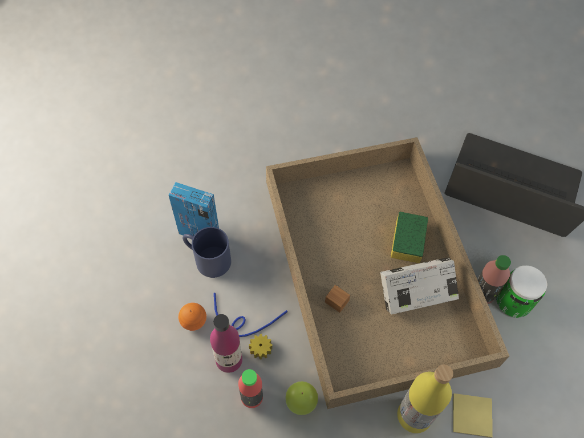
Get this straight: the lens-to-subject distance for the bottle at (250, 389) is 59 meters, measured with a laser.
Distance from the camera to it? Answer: 59 meters can't be right. It looks like about 1.34 meters.
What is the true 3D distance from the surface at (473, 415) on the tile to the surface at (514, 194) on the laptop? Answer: It comes to 0.51 meters.
